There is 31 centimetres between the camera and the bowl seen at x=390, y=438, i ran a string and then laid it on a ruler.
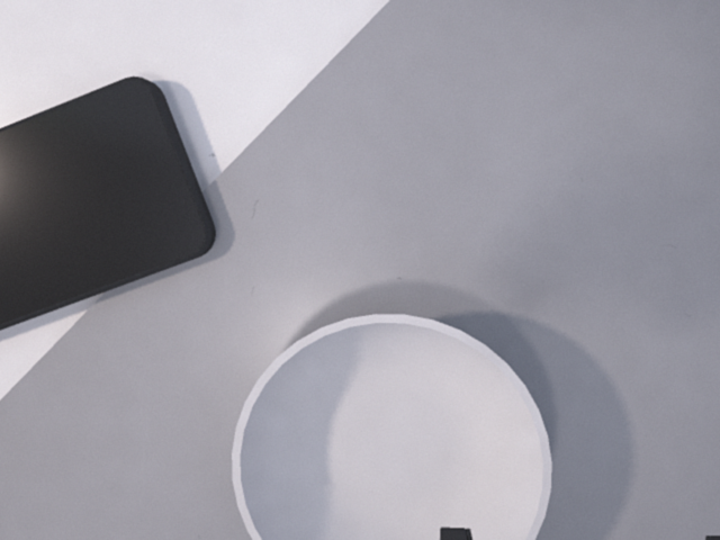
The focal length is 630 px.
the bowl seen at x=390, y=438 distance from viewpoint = 31 centimetres
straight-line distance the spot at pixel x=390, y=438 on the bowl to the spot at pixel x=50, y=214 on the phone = 20 centimetres
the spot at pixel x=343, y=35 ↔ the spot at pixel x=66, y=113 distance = 14 centimetres
